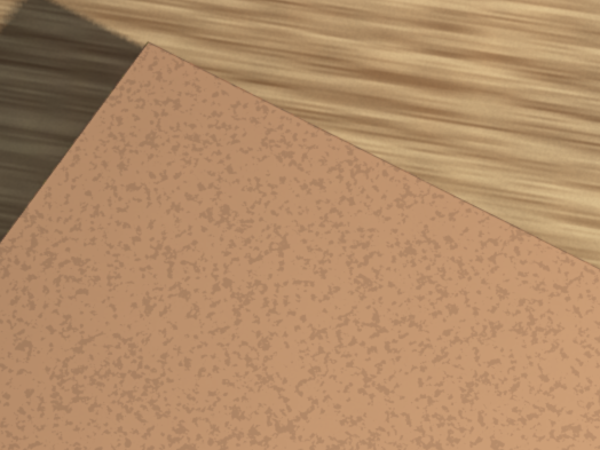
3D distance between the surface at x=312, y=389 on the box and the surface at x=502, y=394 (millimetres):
53
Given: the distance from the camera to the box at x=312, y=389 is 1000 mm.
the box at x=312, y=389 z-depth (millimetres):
1000
